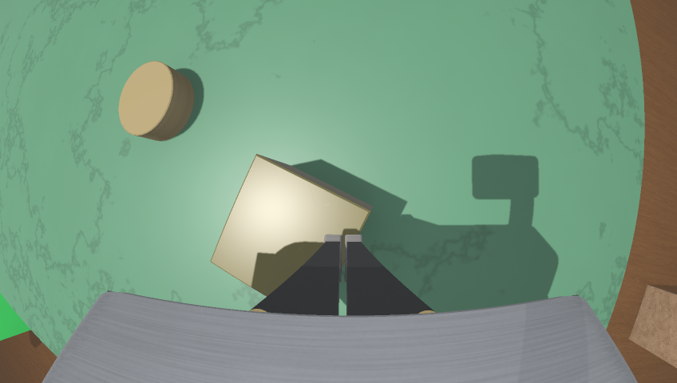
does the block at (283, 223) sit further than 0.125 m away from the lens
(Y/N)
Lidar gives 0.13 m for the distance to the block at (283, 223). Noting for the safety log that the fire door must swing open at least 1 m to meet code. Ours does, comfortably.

Y

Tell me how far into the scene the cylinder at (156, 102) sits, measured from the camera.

Depth: 0.172 m.

